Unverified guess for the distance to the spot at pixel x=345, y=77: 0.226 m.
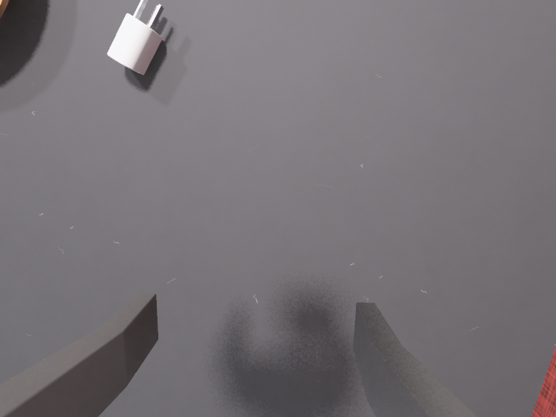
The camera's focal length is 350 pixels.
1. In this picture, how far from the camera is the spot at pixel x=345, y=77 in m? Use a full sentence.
The z-distance from the camera to the spot at pixel x=345, y=77 is 0.287 m.
